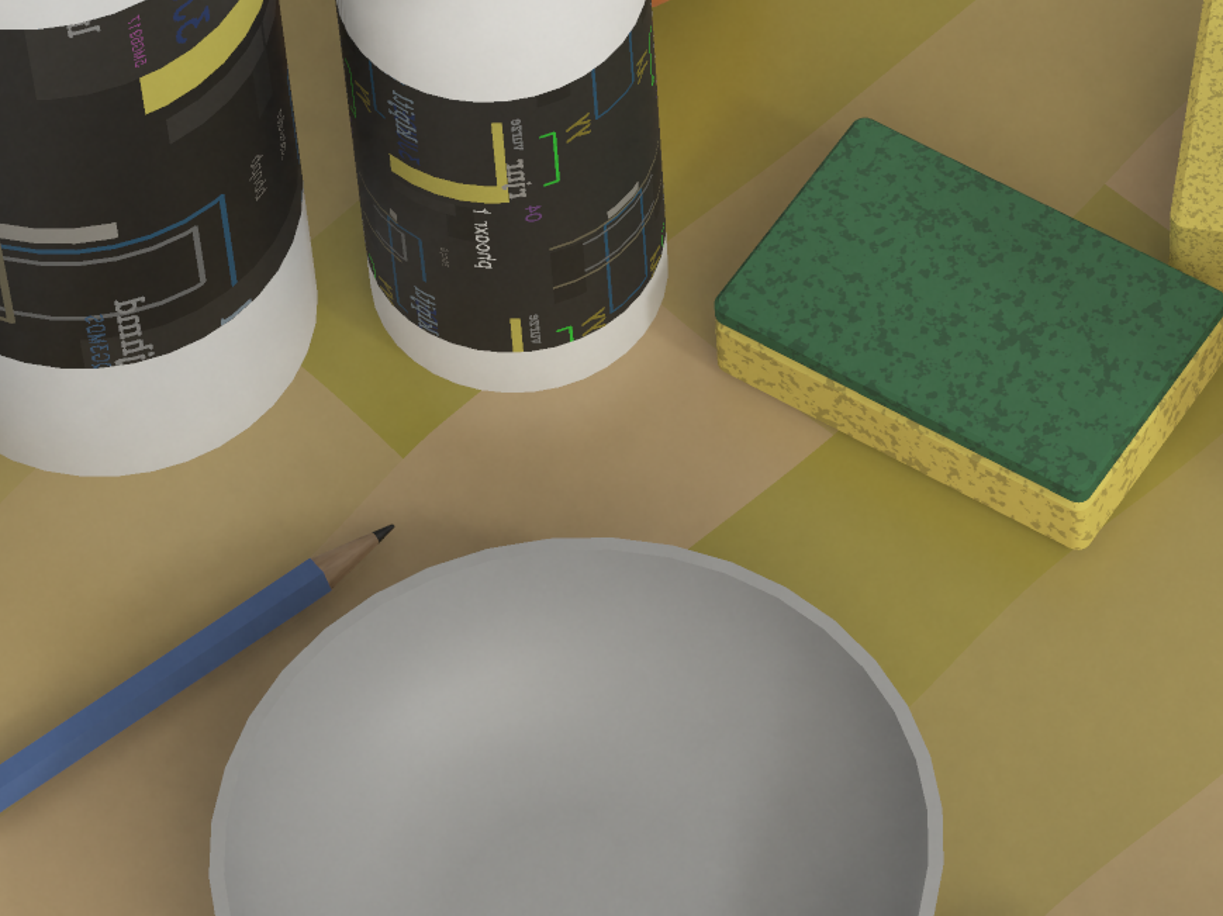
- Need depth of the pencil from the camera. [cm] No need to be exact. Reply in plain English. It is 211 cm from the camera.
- You said it's 211 cm.
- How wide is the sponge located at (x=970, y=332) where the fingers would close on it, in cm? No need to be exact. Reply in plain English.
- 9 cm wide.
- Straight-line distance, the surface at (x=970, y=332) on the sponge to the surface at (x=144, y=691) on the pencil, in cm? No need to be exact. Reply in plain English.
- I get 26 cm.
